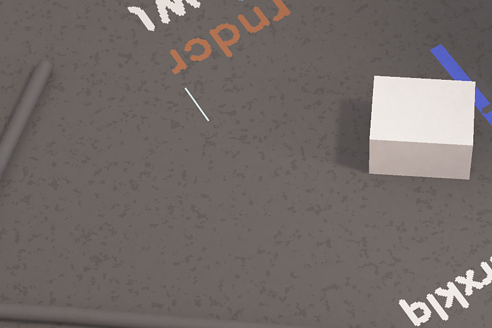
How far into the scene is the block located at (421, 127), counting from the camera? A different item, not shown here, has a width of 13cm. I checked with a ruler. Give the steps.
Real span ≈ 3.8 cm
Edge pixels: (371, 124), (472, 130)
Span in pixels = √((472 - 371)² + (130 - 124)²) = 101 px
Focal length ≈ 1750 px
Distance from the camera = focal length × real span / span in pixels = 1750 × 3.8 / 101 = 65.8 cm
